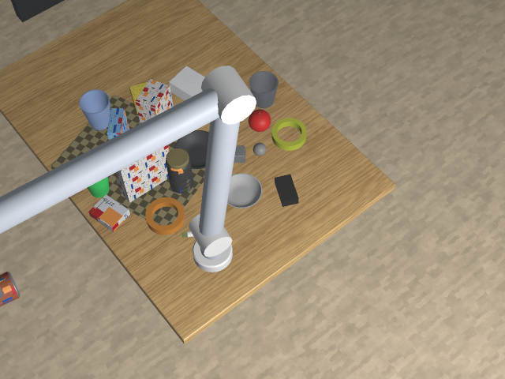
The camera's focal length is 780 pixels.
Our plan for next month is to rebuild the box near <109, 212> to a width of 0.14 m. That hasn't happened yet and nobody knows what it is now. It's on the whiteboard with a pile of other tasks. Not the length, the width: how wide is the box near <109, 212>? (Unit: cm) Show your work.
Distance from the camera: about 220.6 cm
Opposite edges: (96, 203), (122, 222)
Apparent size = sqrt((122 - 96)^2 + (222 - 203)^2) = 32 px
Actual size = distance from the camera * apparent size / focal length = 220.6 * 32 / 780 = 9.1 cm
